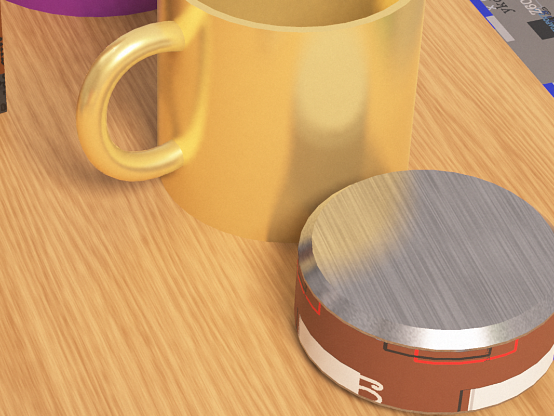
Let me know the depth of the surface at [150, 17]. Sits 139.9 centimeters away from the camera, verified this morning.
139.9 centimeters
